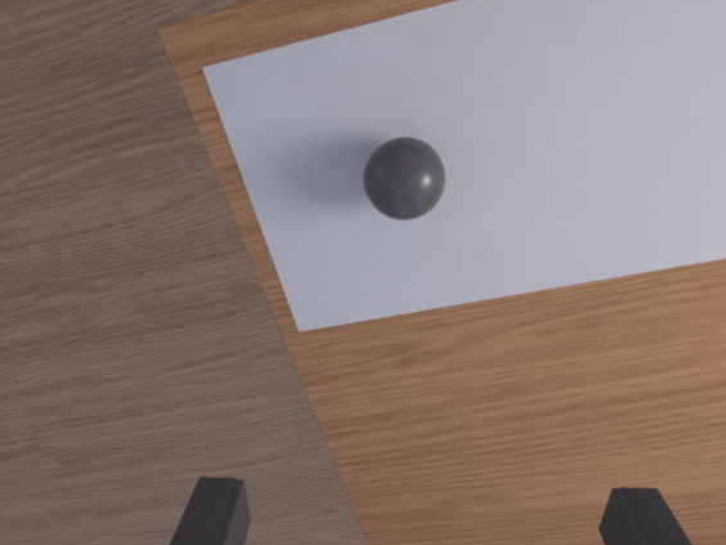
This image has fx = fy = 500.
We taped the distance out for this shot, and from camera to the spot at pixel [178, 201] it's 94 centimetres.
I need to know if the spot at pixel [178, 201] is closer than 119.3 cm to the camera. yes
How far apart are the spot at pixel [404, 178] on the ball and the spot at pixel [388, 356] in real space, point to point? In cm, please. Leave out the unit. 16.7
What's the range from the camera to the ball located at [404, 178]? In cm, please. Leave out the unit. 27.6
